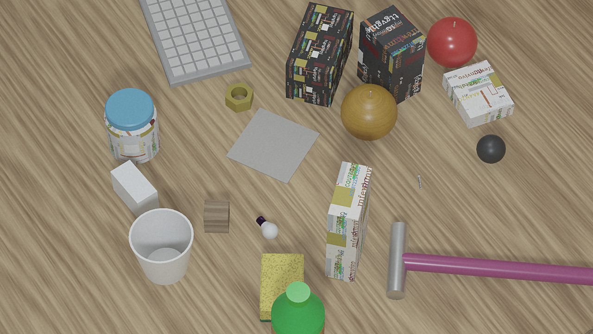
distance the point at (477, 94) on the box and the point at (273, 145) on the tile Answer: 0.32 m.
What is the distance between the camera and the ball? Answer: 1.98 m.
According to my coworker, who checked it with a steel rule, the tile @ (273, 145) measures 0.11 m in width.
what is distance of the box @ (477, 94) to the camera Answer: 2.21 m.
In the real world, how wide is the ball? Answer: 0.05 m.
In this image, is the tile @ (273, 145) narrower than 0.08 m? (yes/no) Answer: No.
